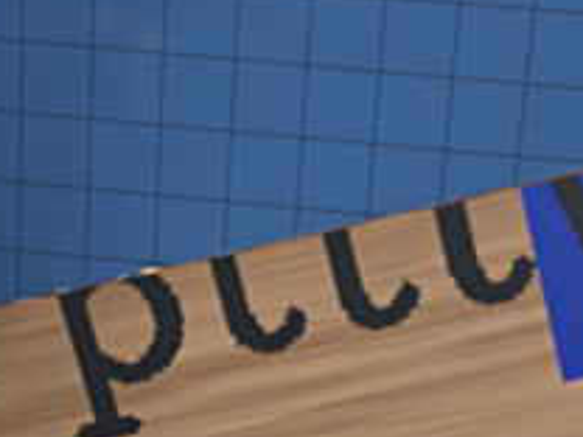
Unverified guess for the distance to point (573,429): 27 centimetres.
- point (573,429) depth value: 13 centimetres
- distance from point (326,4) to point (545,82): 3 centimetres
